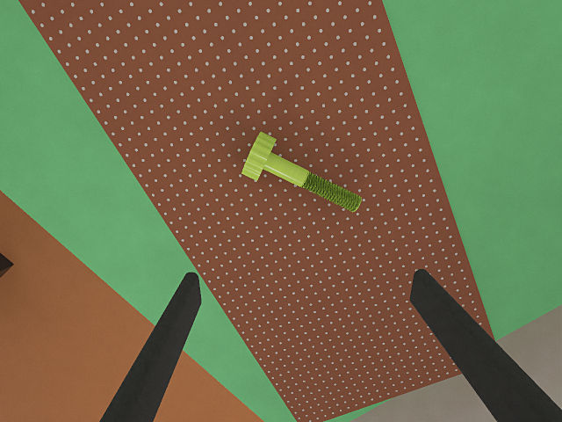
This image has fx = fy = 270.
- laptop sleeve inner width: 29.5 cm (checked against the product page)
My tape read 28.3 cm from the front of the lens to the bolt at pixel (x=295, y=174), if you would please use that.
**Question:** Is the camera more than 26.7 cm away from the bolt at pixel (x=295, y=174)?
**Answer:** yes

